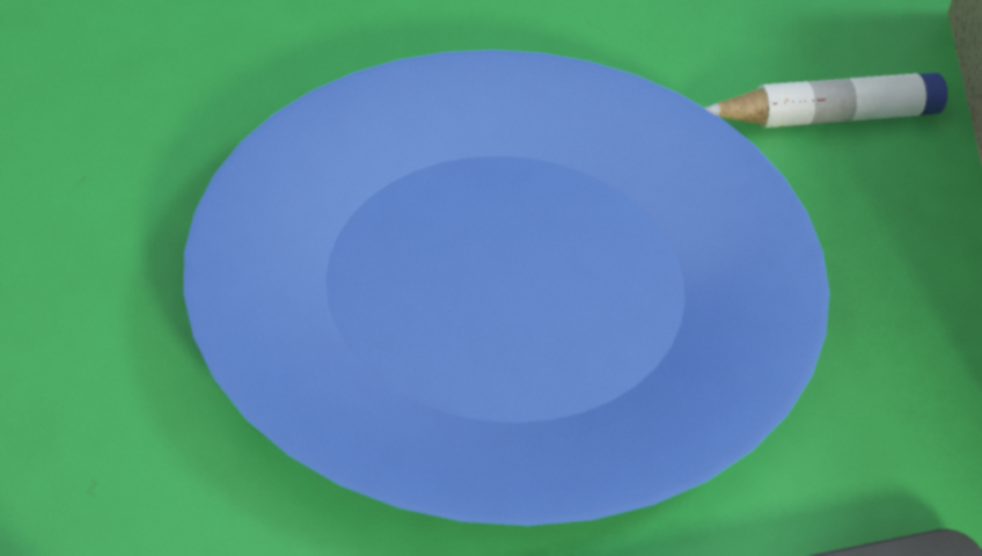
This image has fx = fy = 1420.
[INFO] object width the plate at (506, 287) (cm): 21.2
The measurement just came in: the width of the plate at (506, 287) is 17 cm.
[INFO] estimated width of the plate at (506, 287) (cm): 17
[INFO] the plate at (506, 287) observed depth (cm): 38.8
